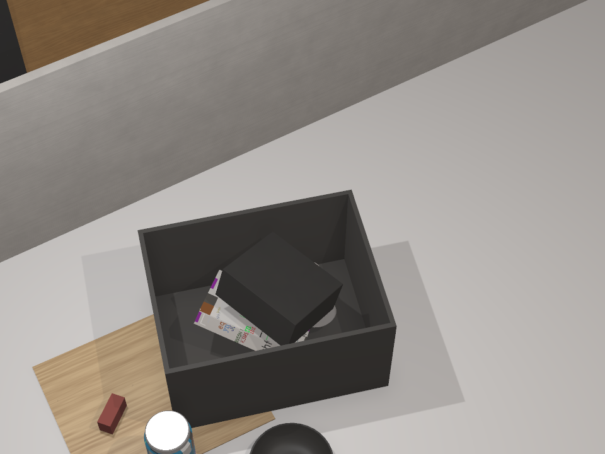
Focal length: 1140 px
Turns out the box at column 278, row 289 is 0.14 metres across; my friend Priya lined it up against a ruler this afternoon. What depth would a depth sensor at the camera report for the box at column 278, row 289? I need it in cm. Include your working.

Actual size ≈ 14.0 cm, as given
Endpoints: (238, 257), (319, 320)
Size in the image = √((319 - 238)² + (320 - 257)²) = 103 px
Distance from the camera = focal length × actual size / size in the image = 1140 × 14.0 / 103 = 155.0 cm
